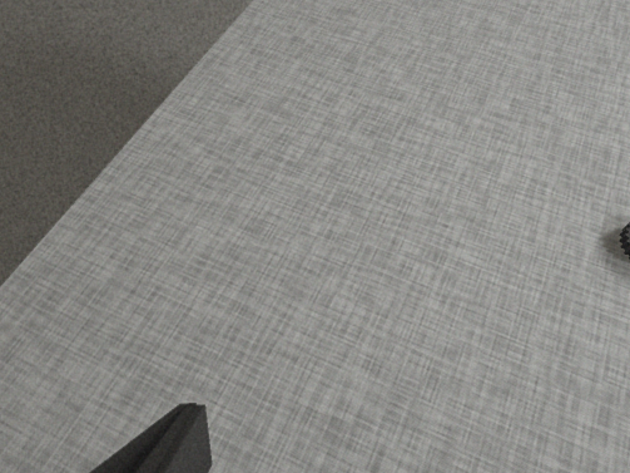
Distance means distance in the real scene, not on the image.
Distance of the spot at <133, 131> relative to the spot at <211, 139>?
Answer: 114.2 centimetres
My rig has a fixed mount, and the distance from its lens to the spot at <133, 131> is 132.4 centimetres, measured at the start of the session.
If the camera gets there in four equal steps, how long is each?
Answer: 33.1 centimetres
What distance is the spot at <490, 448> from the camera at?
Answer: 18.9 centimetres
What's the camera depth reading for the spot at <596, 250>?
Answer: 22.7 centimetres
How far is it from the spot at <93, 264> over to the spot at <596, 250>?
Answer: 26.7 centimetres
